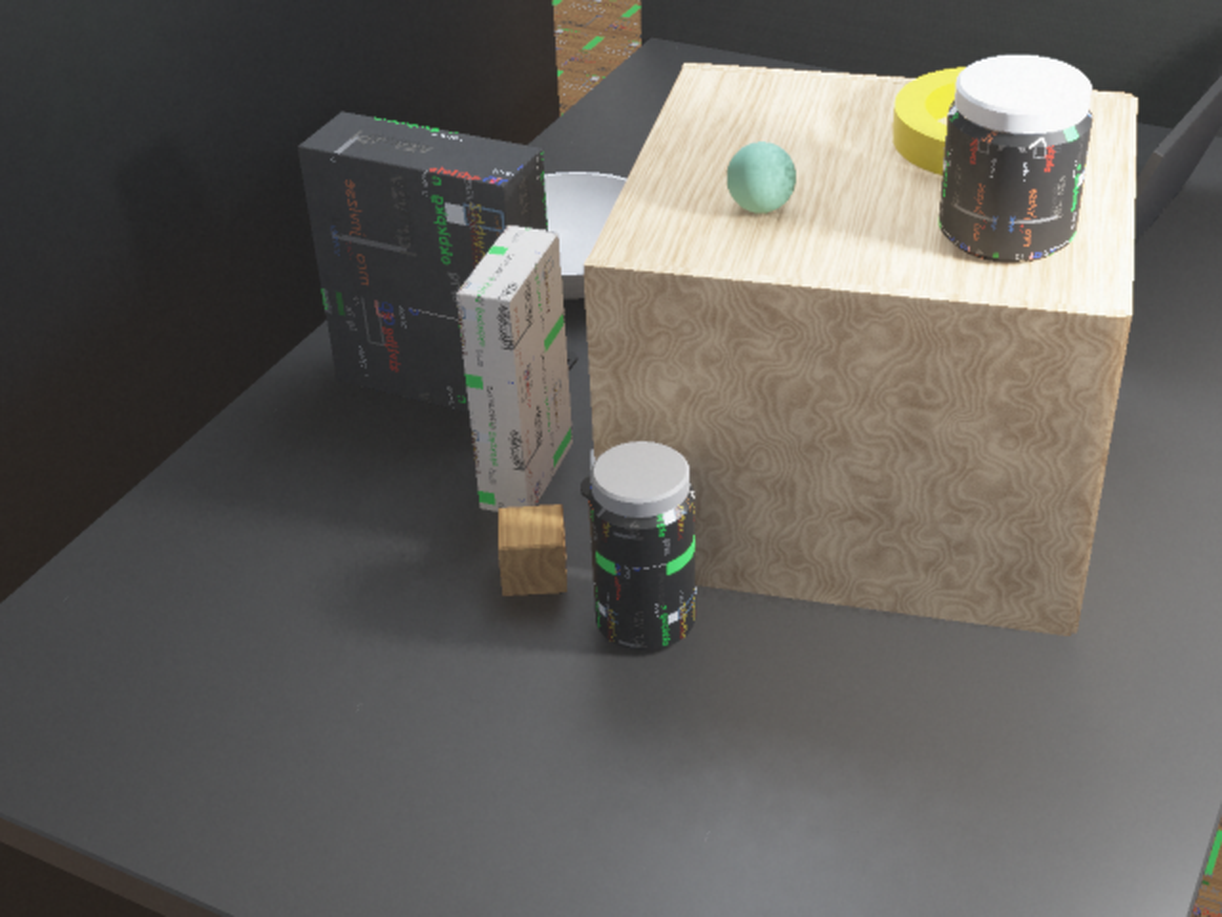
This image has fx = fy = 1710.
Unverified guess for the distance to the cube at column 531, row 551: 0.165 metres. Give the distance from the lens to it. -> Around 1.114 metres
